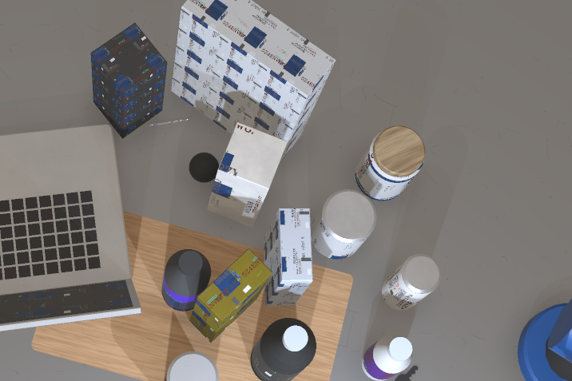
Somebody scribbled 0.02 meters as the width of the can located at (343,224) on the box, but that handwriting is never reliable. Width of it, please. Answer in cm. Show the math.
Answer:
Depth: about 162.7 cm
Endpoints: (320, 209), (365, 239)
Size in the image = sqrt((365 - 320)^2 + (239 - 209)^2) = 54 px
Focal length: about 1220 px
Physical size = depth * size in the image / focal length = 162.7 * 54 / 1220 = 7.2 cm
